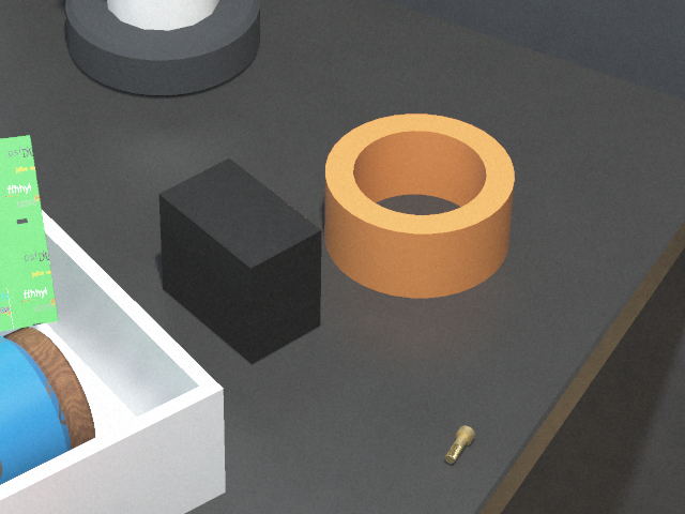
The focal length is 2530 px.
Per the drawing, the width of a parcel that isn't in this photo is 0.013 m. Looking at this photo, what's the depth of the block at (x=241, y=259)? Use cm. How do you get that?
Physical size ≈ 11.5 cm
Edge pixels: (163, 192), (319, 324)
Size in pixels = √((319 - 163)² + (324 - 192)²) = 204 px
Distance from the camera = focal length · physical size / size in pixels = 2530 · 11.5 / 204 = 142.6 cm
